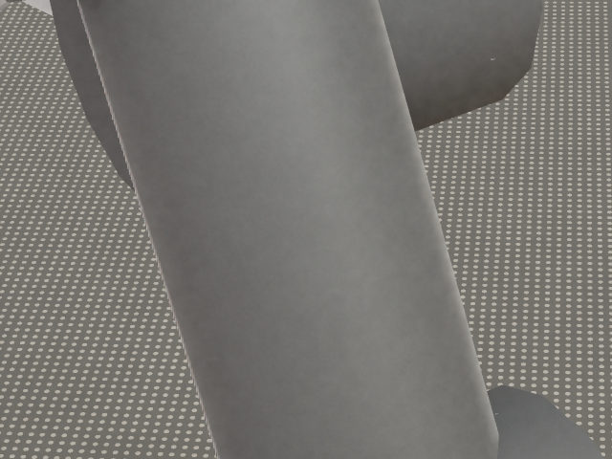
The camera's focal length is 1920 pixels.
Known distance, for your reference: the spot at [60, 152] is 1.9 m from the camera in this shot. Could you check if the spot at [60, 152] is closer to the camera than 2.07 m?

Yes.

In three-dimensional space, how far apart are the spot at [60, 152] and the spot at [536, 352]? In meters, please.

0.559

